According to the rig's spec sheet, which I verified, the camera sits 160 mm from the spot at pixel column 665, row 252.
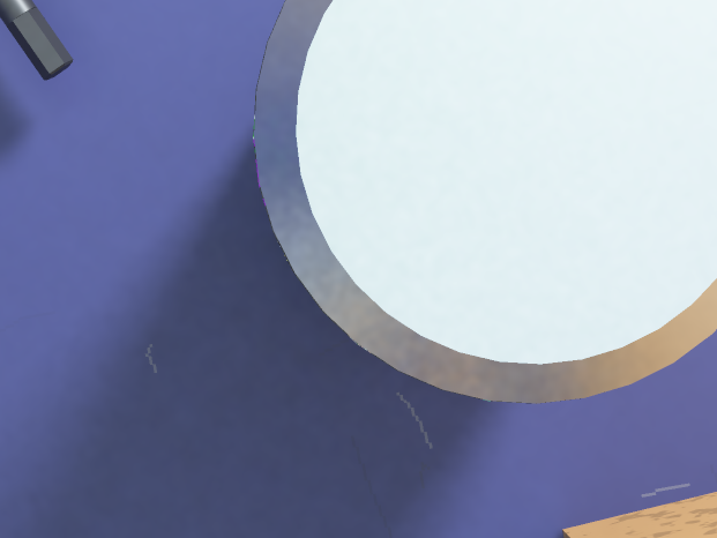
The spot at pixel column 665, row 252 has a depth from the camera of 160 mm.
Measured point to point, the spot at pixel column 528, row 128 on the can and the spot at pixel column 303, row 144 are 17 mm apart.
